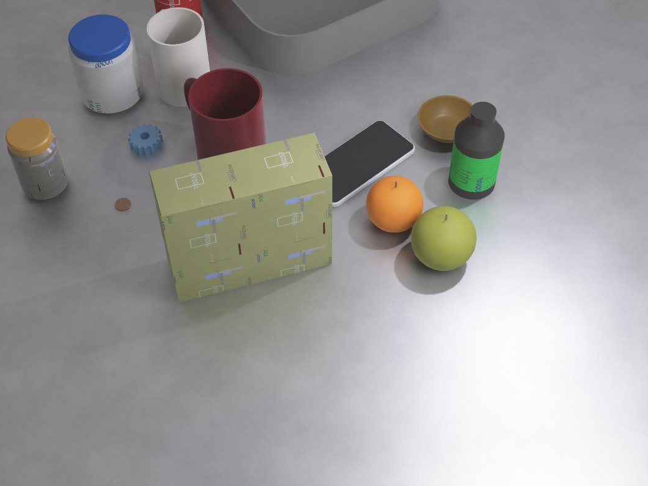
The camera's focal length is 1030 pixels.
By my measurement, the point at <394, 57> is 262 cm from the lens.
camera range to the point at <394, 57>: 262 cm
